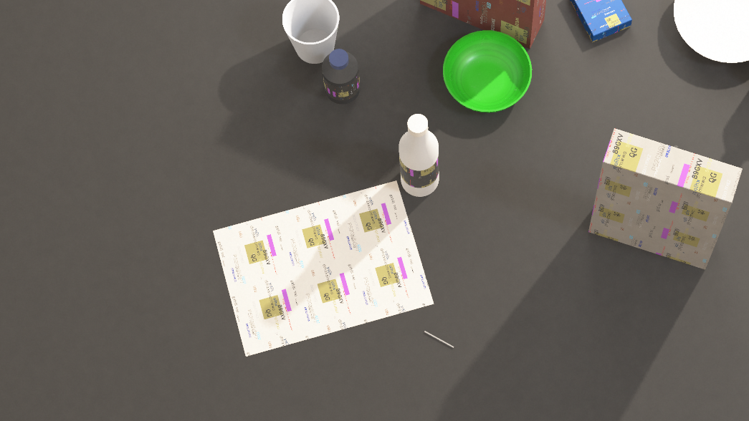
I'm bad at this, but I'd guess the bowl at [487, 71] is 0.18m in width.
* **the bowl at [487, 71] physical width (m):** 0.14
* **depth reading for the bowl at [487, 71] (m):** 3.1
